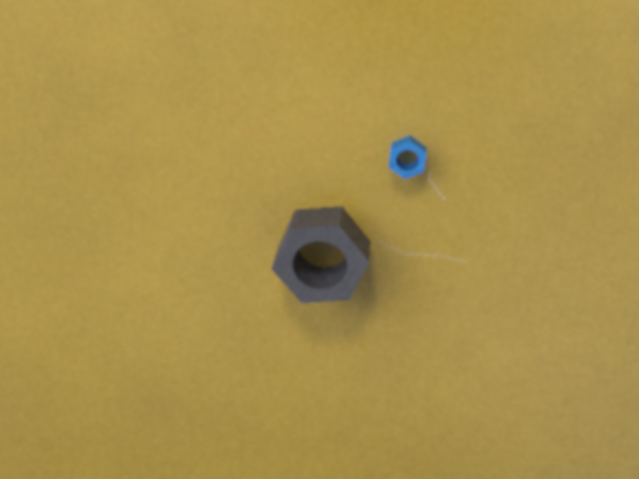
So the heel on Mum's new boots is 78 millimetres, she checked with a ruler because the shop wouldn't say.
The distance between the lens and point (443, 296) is 325 millimetres.
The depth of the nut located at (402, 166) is 297 millimetres.
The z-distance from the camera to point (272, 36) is 283 millimetres.
